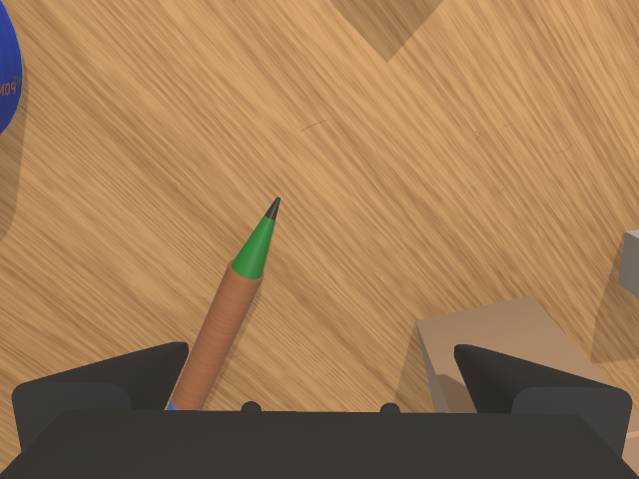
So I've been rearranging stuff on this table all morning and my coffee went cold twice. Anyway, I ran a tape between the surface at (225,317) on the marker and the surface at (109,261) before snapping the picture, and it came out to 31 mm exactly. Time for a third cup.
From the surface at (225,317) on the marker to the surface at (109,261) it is 31 mm.
